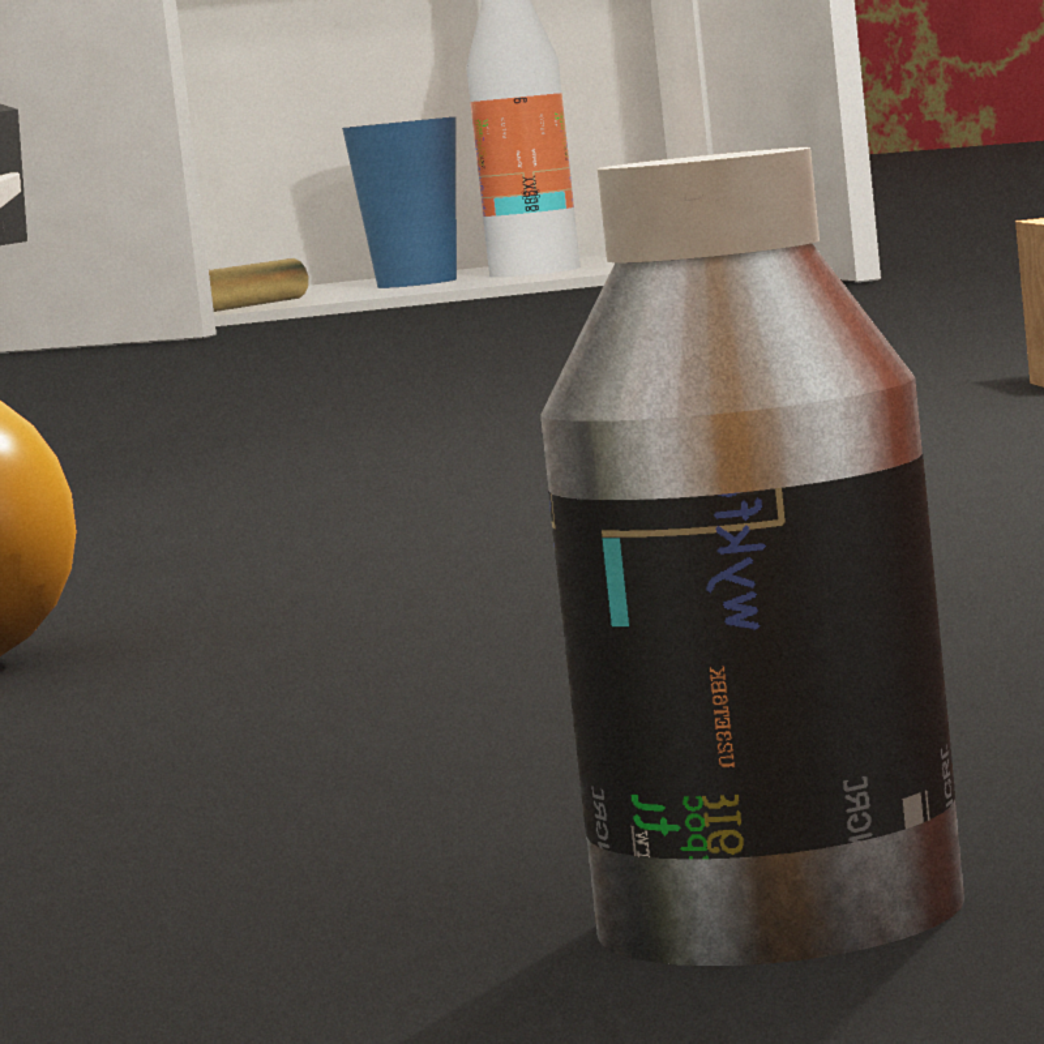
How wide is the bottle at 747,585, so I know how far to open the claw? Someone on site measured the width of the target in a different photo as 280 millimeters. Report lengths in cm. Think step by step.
Depth ≈ 47.6 cm
Endpoints: (558, 577), (930, 540)
Span in the image = √((930 - 558)² + (577 - 540)²) = 374 px
Focal length ≈ 3420 px
True span = depth · span in the image / focal length = 47.6 · 374 / 3420 = 5.2 cm
